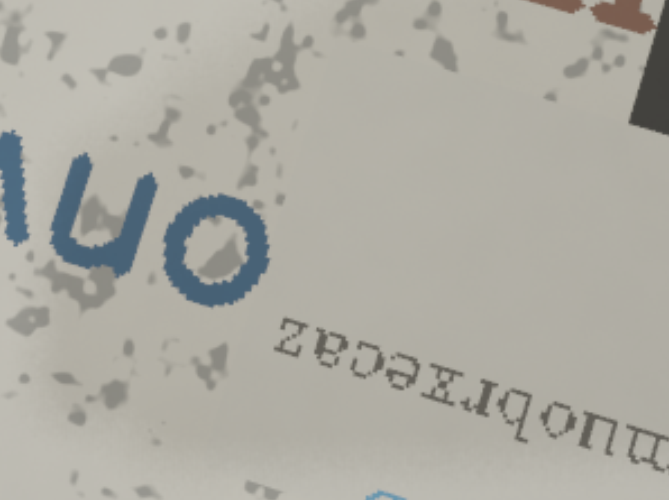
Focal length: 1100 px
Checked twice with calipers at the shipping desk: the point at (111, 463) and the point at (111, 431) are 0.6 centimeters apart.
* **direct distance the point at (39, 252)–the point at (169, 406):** 4 centimeters
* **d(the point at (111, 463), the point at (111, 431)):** 0.6 centimeters
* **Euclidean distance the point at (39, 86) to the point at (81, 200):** 2.4 centimeters
